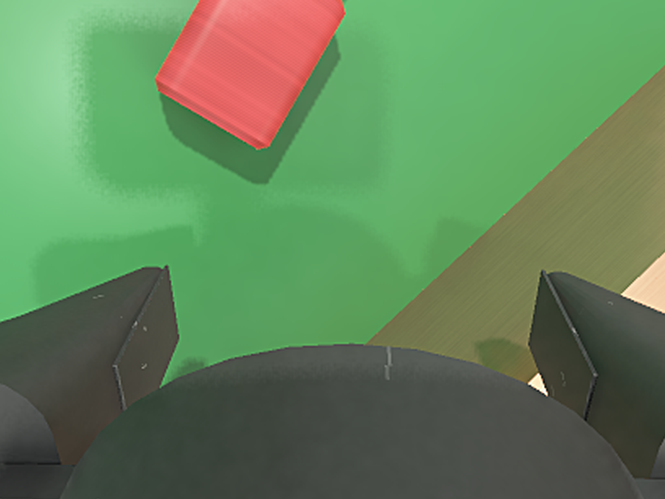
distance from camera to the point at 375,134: 18 cm.
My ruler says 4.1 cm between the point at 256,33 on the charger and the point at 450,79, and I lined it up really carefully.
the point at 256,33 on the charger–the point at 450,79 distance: 4.1 cm.
